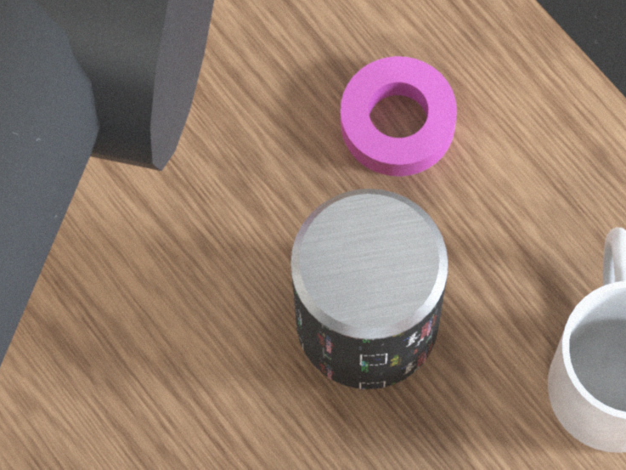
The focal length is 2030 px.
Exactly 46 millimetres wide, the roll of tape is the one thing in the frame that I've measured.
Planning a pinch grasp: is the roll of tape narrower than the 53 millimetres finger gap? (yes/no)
Yes.

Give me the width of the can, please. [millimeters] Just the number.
53

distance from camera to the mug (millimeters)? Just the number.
783

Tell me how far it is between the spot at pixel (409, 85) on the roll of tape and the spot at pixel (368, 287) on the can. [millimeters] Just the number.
127

